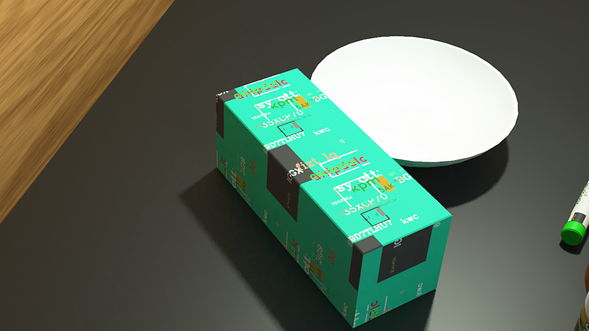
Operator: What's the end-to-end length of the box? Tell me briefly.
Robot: It's 20.2 centimetres long.
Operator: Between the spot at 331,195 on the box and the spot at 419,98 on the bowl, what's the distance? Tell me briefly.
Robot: Around 23.1 centimetres.
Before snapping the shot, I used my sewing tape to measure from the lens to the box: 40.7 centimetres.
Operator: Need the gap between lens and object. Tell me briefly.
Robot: It's 40.7 centimetres away.
